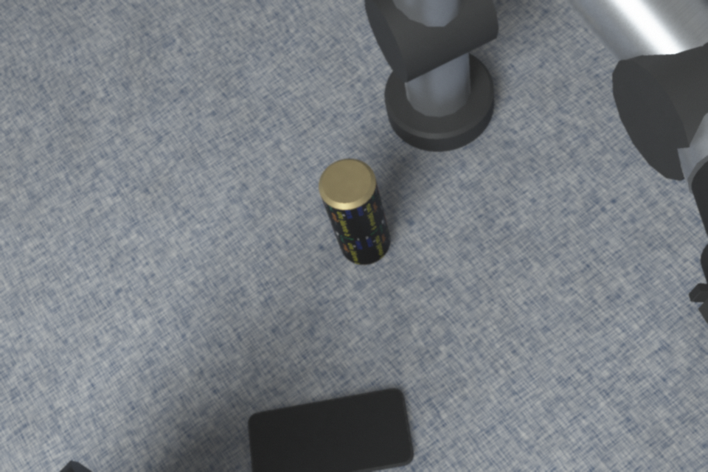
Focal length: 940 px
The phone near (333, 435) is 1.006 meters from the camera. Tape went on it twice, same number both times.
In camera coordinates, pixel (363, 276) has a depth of 1.091 meters.
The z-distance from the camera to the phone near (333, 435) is 1.006 meters.
